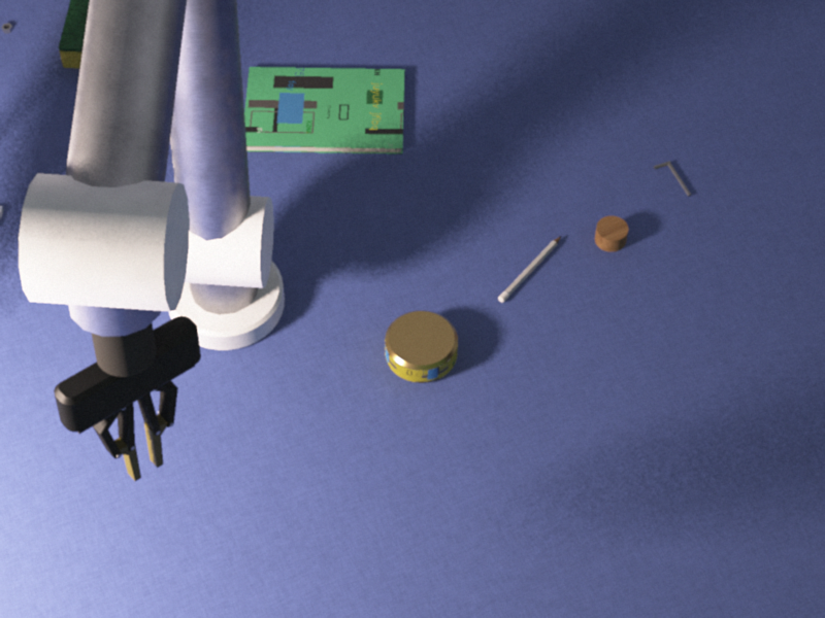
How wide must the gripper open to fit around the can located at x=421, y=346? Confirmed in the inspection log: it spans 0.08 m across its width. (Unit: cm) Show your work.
True size ≈ 8.0 cm, as given
Answer: 8.0 cm
